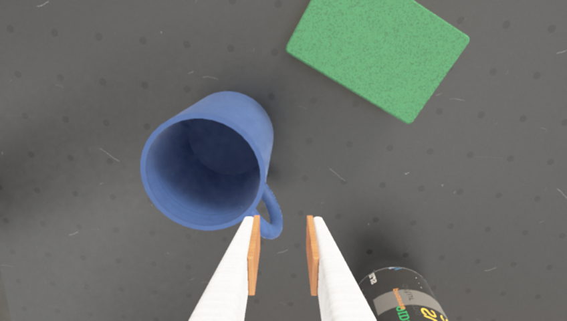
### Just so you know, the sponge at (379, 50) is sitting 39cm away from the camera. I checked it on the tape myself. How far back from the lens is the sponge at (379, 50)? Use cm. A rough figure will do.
39cm

